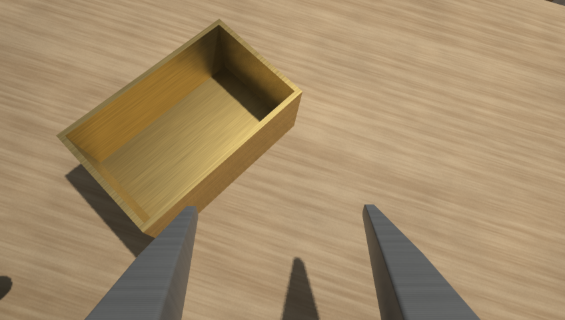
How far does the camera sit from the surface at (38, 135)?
20 centimetres from the camera.
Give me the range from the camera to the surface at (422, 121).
22.3 centimetres.
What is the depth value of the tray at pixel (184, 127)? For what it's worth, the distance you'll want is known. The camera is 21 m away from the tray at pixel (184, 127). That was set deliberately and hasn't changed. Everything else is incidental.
That 21 m doesn't fit this picture. I'd estimate 20.6 centimetres.
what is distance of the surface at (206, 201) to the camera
It's about 18.6 centimetres away.
